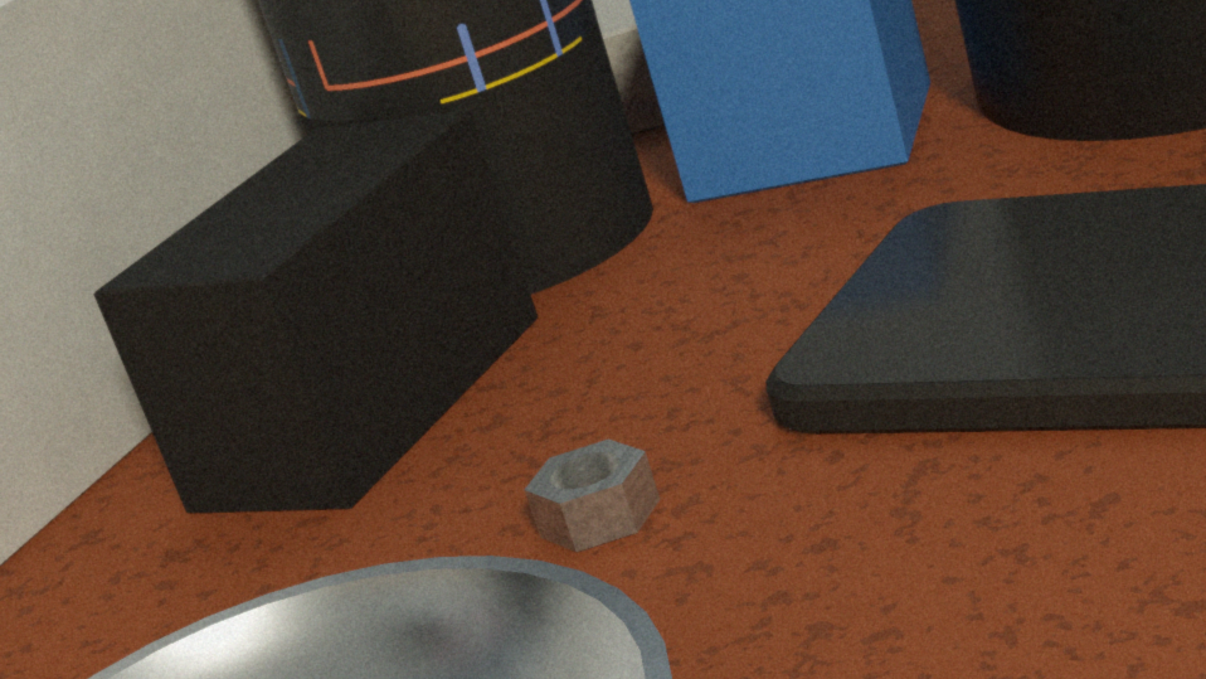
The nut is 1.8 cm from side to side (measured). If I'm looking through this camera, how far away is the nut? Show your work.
Physical size = 1.8 cm (as stated)
Endpoints: (532, 515), (652, 476)
Size in the image = √((652 - 532)² + (515 - 476)²) = 126 px
Focal length ≈ 2210 px
Depth = focal length · physical size / size in the image = 2210 · 1.8 / 126 = 31.6 cm
